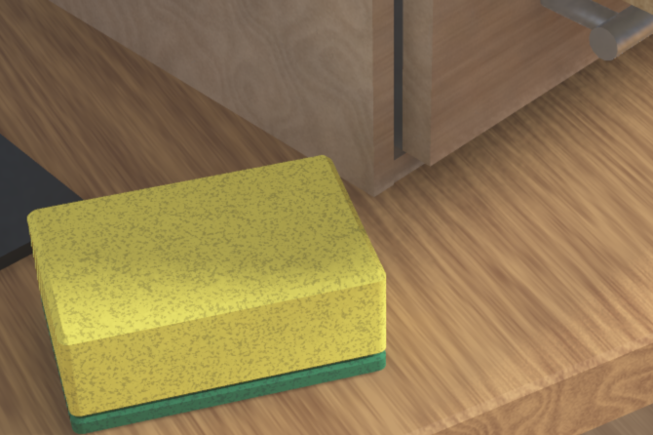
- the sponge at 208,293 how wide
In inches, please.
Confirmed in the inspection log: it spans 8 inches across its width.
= 8
